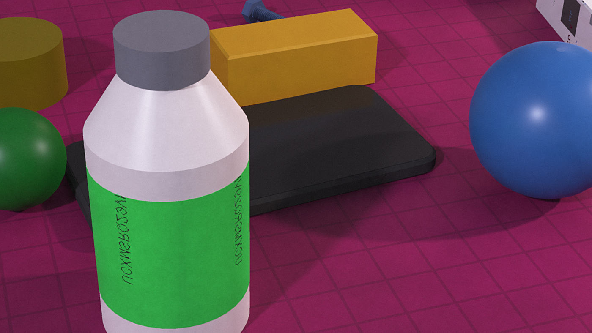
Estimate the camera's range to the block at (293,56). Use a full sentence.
The z-distance from the camera to the block at (293,56) is 0.514 m.
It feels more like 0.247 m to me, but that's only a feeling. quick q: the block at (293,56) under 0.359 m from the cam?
no
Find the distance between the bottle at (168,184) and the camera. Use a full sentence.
The camera is separated from the bottle at (168,184) by 0.331 m.
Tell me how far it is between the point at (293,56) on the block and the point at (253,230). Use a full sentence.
Taking depth into account, the point at (293,56) on the block and the point at (253,230) are 0.113 m apart.
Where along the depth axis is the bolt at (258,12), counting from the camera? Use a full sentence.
The bolt at (258,12) has a depth from the camera of 0.591 m.
